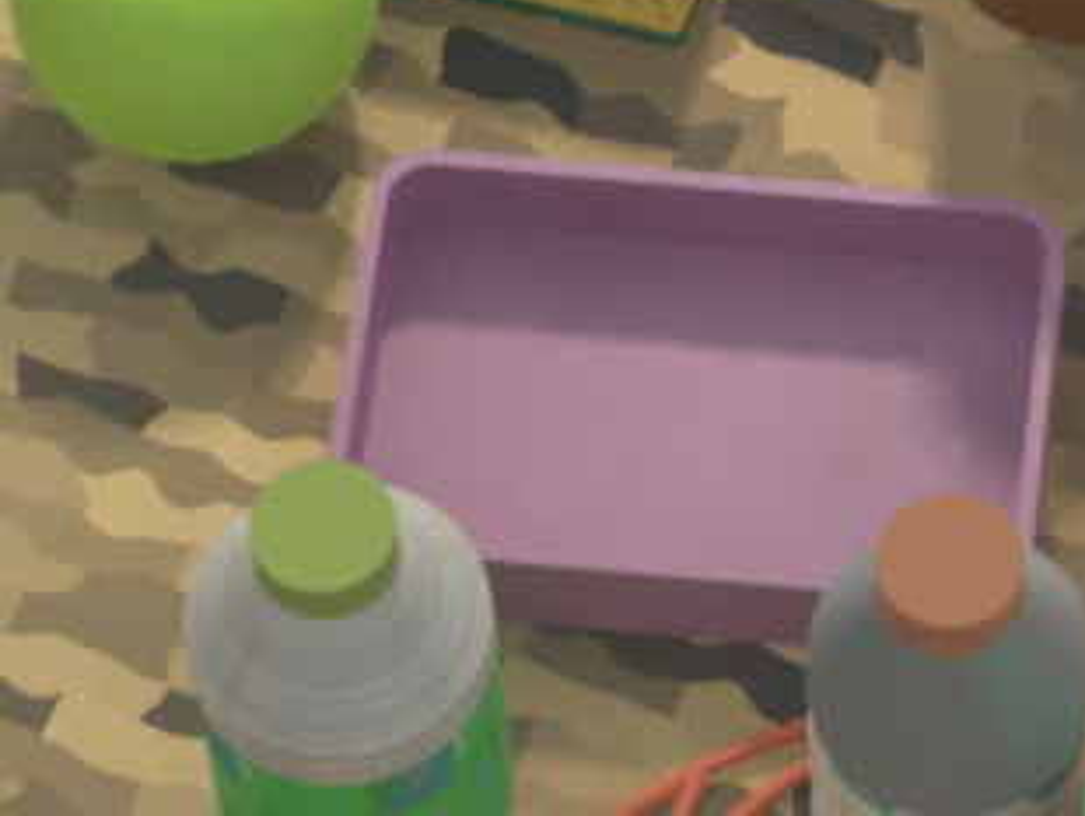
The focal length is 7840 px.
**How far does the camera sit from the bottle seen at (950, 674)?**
Around 1.58 meters

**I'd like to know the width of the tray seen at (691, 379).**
Around 0.11 meters

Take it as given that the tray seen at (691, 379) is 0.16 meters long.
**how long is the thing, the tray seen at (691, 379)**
0.16 meters

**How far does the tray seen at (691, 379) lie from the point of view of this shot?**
Around 1.79 meters

